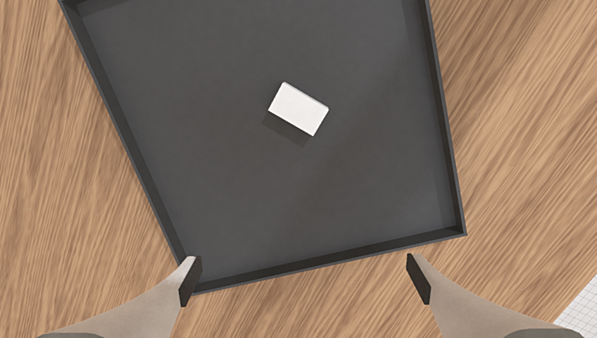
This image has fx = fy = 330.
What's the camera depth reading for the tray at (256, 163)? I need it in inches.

8.5in or so.

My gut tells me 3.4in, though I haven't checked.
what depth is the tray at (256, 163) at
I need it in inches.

Roughly 8.5in.

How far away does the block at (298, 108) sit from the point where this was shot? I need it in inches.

I'd estimate 7.6in.

